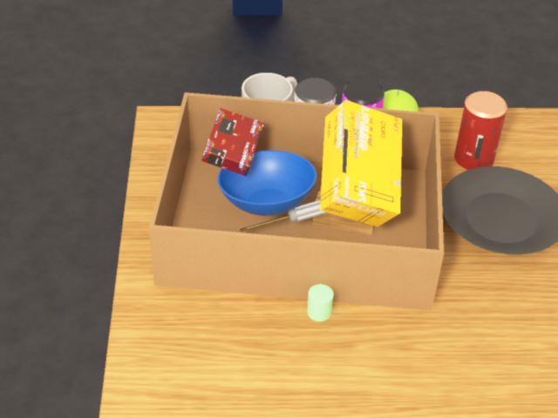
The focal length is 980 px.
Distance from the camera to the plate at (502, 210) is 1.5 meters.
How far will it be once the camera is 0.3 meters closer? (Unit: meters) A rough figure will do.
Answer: 1.2 meters
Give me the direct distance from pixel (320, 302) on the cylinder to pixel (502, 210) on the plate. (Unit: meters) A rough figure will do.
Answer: 0.4 meters
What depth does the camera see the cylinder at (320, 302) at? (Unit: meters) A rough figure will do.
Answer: 1.3 meters
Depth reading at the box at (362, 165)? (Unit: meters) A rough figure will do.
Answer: 1.3 meters
